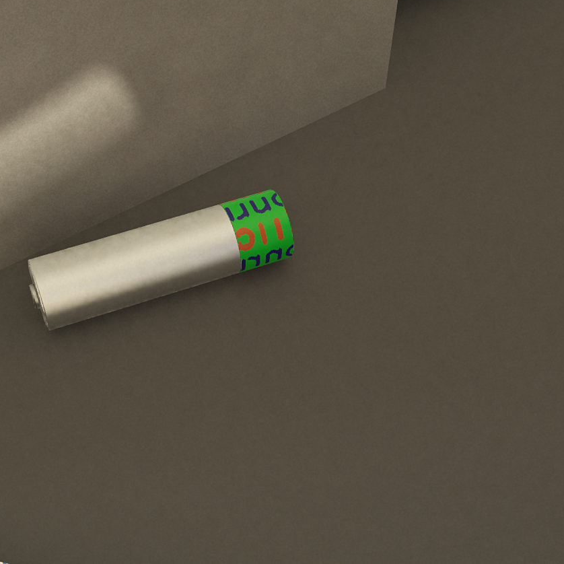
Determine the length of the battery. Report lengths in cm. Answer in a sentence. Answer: My estimate is 6.6 centimeters.
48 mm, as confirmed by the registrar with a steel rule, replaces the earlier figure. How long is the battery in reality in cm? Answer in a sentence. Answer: The answer is 4.8 centimeters.
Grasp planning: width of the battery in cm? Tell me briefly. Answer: 1.3 centimeters
